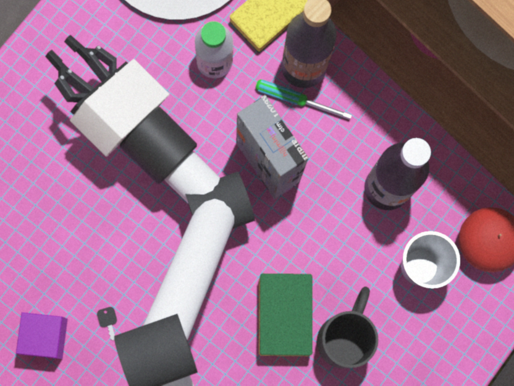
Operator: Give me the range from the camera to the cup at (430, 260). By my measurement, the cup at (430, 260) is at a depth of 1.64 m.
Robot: Based on your figure, 1.64 m.
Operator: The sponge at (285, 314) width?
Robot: 0.07 m
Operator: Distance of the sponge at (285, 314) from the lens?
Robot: The depth is 1.58 m.
